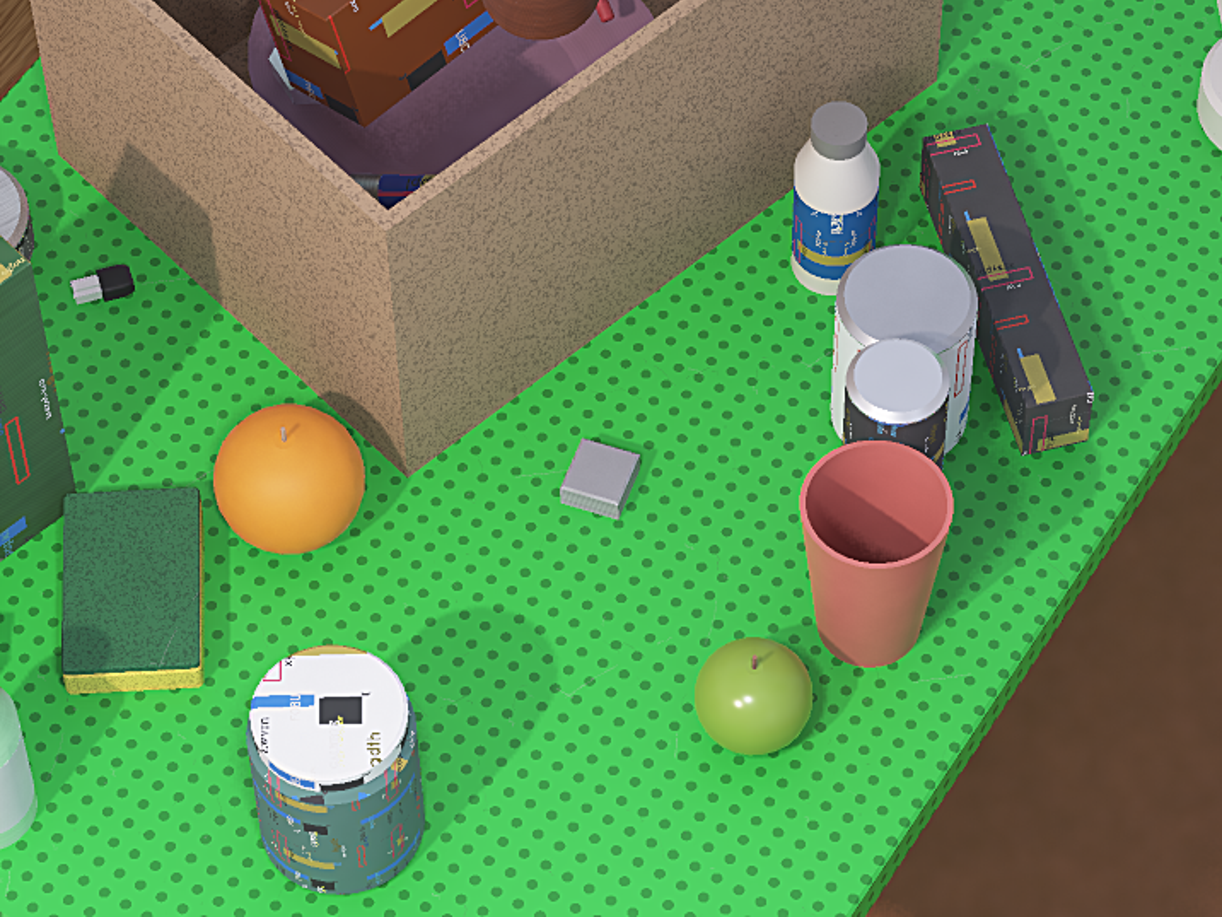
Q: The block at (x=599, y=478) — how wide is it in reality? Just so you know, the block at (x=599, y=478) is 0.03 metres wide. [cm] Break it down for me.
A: Physical span ~ 3.0 cm (your figure)
No estimate is needed, so the answer is 3.0 cm.
